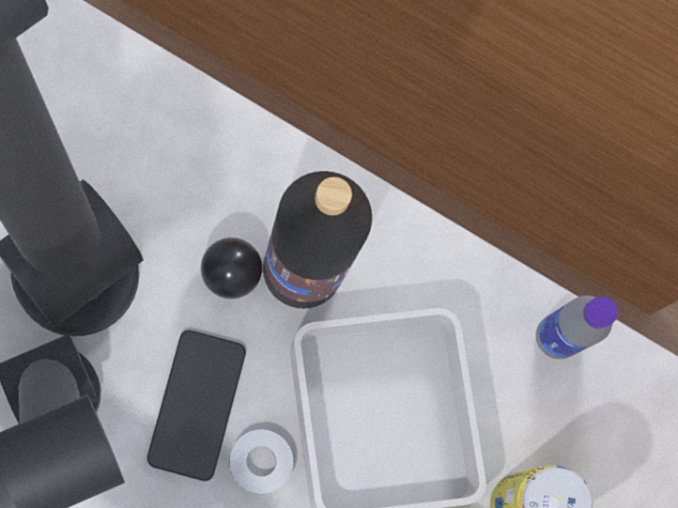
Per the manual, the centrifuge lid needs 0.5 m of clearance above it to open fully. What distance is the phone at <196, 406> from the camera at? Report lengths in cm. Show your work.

True span: about 7.2 cm
Opposite edges: (164, 396), (229, 414)
Span in pixels = sqrt((229 - 164)^2 + (414 - 396)^2) = 67 px
Focal length: about 1300 px
Depth = focal length * true span / span in pixels = 1300 * 7.2 / 67 = 139.7 cm
